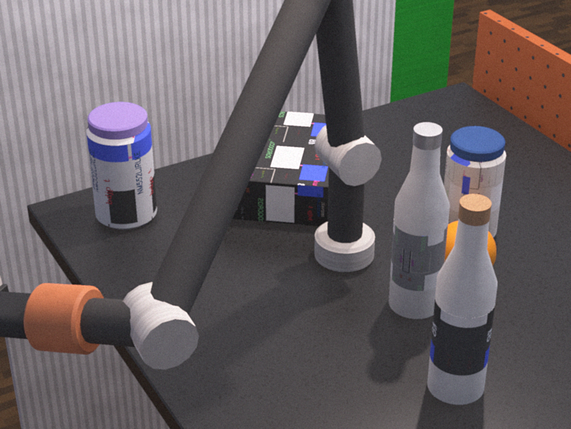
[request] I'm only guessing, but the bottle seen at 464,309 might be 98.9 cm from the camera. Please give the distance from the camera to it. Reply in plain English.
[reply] 110.9 cm from the camera.
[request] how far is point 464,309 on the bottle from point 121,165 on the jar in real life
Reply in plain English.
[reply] approx 49.2 cm
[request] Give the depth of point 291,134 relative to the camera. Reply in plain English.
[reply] Around 152.7 cm.
